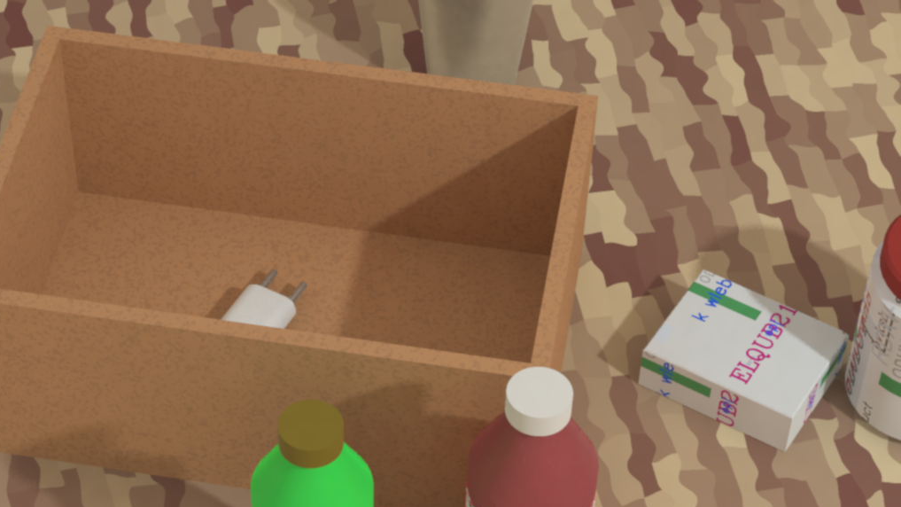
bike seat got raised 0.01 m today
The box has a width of 0.09 m.
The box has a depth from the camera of 1.29 m.
